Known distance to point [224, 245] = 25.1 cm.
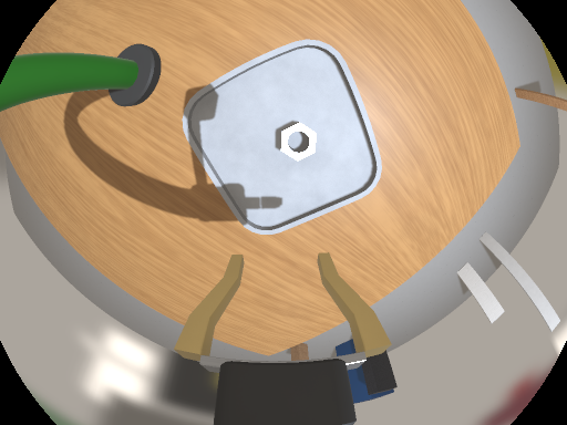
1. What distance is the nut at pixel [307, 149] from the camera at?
17.3 cm
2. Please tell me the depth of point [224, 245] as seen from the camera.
25.1 cm
